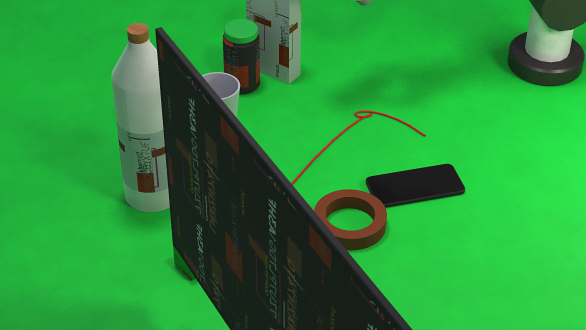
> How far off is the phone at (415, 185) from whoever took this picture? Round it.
1.9 m.
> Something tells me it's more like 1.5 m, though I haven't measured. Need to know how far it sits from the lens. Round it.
1.9 m.
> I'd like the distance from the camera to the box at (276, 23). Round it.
2 m.
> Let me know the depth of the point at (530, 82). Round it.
2.1 m.
